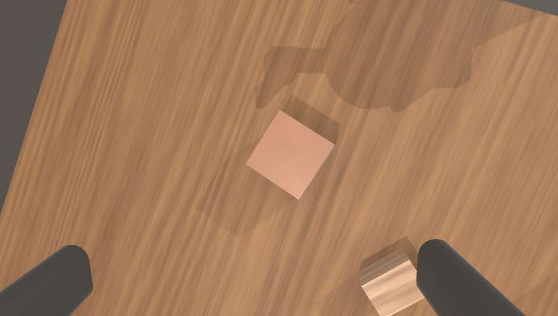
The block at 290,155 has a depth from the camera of 270mm.
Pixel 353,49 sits 312mm from the camera.
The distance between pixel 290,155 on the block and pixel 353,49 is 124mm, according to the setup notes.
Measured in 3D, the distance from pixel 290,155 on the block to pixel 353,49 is 124mm.
